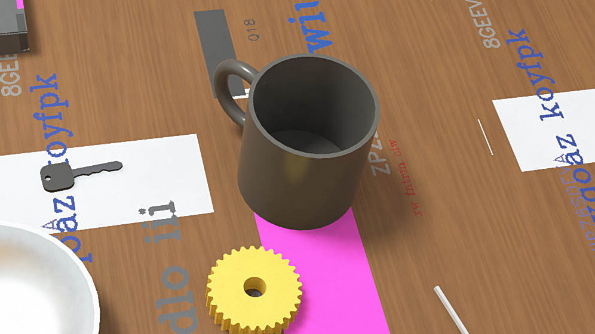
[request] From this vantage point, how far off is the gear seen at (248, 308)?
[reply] About 657 mm from the camera.
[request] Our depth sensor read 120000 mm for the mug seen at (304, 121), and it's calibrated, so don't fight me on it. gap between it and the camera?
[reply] Roughly 746 mm. The 120000 mm figure must have the wrong number or unit.
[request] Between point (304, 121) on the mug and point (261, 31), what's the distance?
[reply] About 100 mm.
